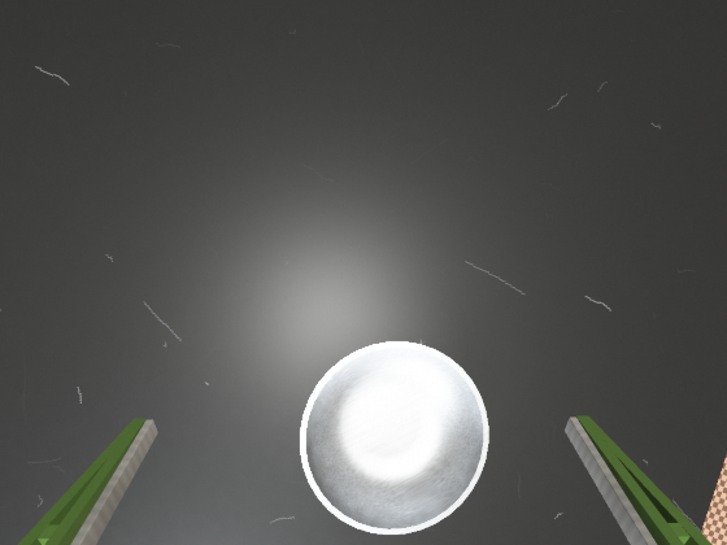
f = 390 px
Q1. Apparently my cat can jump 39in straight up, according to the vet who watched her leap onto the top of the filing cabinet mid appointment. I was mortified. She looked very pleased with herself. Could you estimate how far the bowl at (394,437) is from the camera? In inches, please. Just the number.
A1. 9

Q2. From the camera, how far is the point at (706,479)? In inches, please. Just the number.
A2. 10.1

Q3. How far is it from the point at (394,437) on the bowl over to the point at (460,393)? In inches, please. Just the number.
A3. 1.9

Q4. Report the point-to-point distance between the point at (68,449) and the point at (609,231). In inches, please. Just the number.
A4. 13.9

